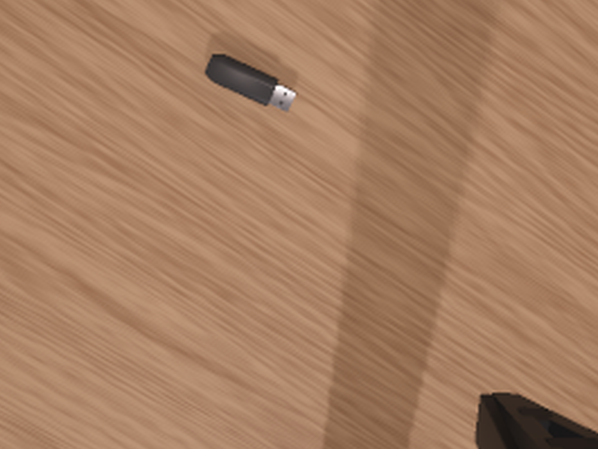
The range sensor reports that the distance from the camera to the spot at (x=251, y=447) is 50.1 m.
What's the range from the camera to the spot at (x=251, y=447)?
Roughly 50.1 cm. The 50.1 m figure must have the wrong number or unit.
